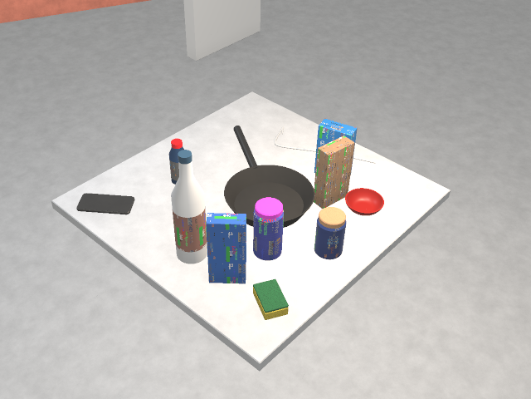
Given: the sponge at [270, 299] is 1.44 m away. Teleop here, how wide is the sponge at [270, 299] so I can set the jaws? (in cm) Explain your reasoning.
Distance from the camera = 144.0 cm (given)
Edge pixels: (258, 304), (282, 294)
Size in pixels = √((282 − 258)² + (304 − 294)²) = 26 px
Focal length ≈ 640 px
True size = distance from the camera × size in pixels ÷ focal length = 144.0 × 26 ÷ 640 = 5.8 cm
